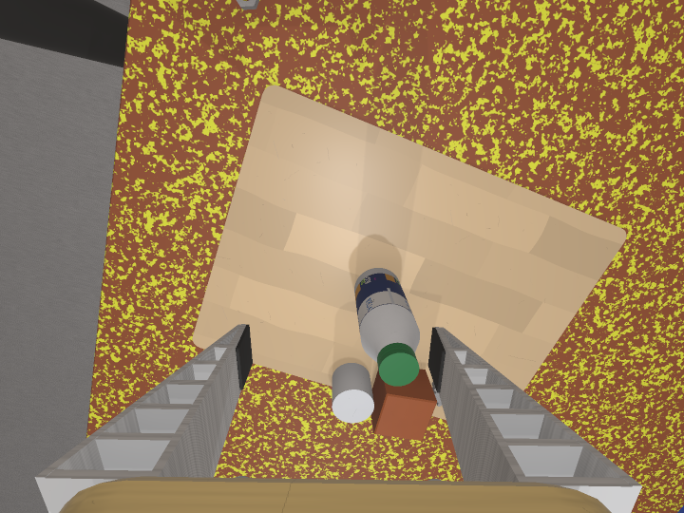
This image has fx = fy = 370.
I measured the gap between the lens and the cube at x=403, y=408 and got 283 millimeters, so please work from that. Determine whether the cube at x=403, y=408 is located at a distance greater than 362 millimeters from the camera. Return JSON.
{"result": false}
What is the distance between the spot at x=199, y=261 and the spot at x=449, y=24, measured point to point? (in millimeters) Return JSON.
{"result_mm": 234}
